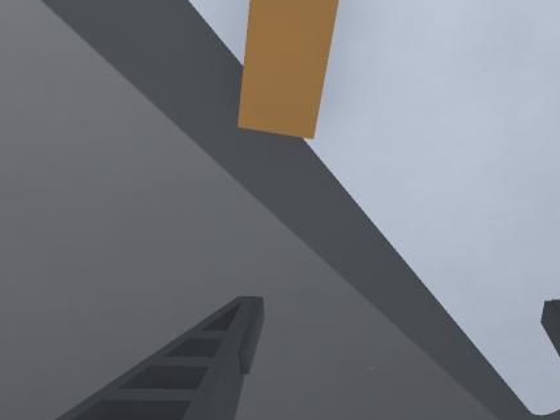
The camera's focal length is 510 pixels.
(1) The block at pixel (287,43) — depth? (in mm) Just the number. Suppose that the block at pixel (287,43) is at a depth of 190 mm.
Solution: 190
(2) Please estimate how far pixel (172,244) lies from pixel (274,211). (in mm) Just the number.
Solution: 55
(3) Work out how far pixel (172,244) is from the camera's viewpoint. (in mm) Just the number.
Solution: 263
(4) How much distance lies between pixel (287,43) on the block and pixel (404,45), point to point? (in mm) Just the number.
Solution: 50
